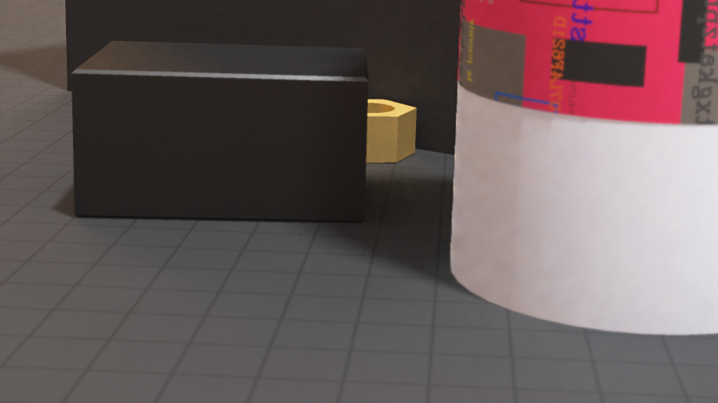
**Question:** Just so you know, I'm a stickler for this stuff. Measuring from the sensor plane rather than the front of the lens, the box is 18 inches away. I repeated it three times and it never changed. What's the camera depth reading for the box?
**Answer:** 18 inches

